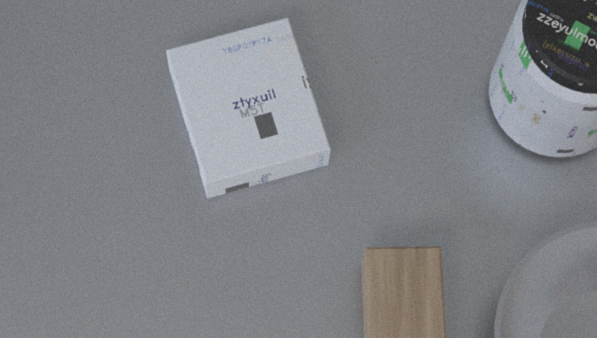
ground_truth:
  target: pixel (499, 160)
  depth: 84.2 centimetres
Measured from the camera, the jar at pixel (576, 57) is 74.2 centimetres away.
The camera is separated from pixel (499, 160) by 84.2 centimetres.
